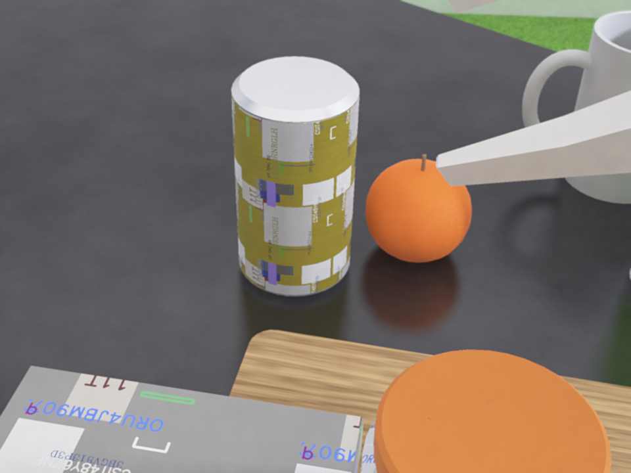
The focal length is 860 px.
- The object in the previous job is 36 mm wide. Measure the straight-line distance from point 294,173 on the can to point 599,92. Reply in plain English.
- From point 294,173 on the can to point 599,92 it is 223 mm.
